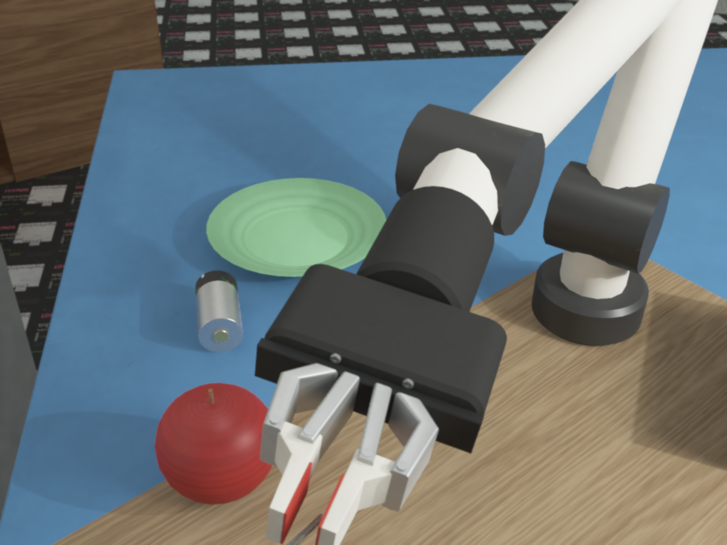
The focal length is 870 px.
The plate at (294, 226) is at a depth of 788mm.
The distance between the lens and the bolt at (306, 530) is 332mm.
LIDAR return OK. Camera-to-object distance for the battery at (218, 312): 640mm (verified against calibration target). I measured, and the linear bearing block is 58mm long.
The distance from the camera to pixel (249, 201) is 803mm.
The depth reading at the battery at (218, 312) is 640mm.
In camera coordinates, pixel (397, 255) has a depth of 422mm.
